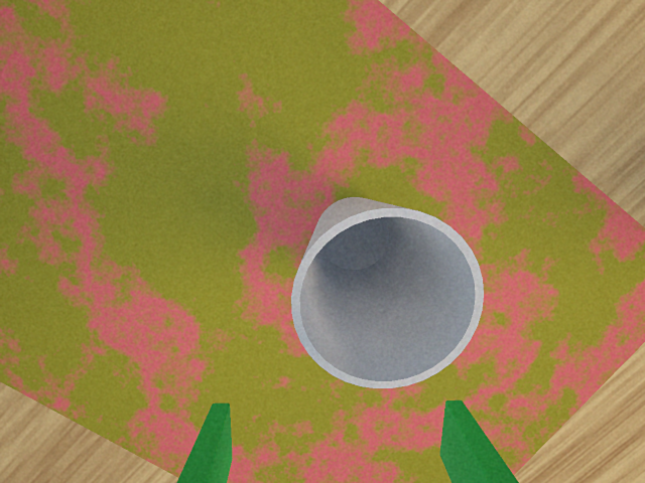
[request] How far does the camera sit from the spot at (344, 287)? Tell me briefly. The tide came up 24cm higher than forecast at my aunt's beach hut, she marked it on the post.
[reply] Estimated at 21.8cm.
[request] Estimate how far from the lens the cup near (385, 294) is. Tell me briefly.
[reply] Estimated at 20.7cm.
